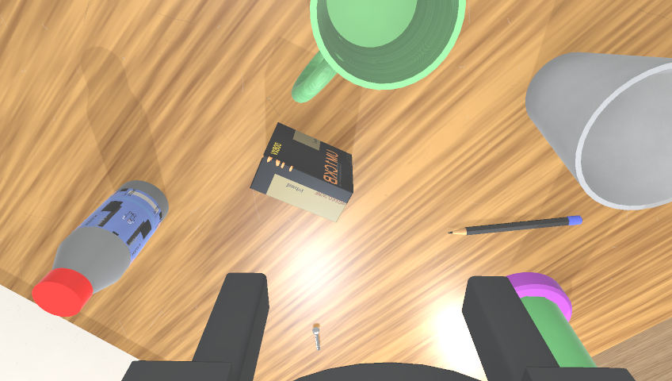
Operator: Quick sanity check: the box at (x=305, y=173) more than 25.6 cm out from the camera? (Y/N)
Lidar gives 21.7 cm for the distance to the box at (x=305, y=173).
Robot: N.
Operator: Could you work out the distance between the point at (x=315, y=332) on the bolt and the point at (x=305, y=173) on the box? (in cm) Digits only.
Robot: 18.9
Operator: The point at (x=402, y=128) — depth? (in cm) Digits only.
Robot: 26
